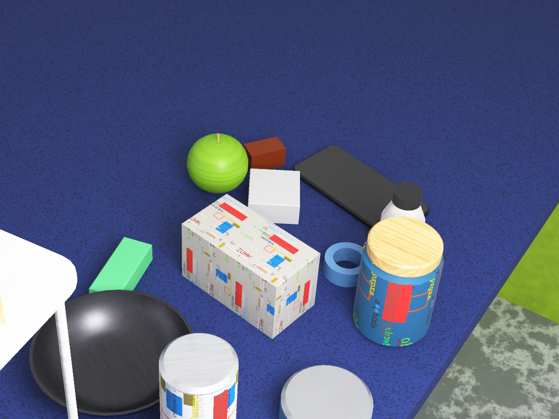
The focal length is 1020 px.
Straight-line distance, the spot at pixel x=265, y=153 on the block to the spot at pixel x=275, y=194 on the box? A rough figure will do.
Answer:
8 cm.
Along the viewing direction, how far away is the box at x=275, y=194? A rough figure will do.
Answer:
115 cm.
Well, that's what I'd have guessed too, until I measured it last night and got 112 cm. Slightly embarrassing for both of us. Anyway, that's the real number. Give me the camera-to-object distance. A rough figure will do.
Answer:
112 cm.
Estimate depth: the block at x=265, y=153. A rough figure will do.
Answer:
118 cm.
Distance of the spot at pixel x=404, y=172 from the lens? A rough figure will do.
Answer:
121 cm.
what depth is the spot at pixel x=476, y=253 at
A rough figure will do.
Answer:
111 cm.
